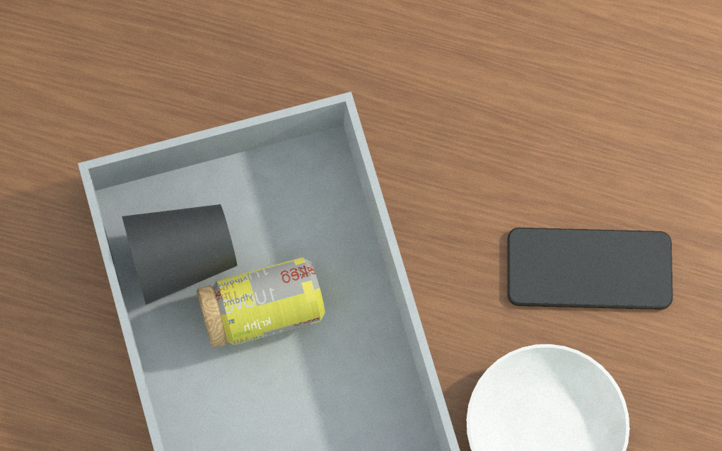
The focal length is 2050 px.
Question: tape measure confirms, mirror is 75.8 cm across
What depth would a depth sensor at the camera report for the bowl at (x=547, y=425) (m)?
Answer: ~1.9 m.

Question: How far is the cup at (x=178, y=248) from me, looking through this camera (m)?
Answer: ~1.85 m.

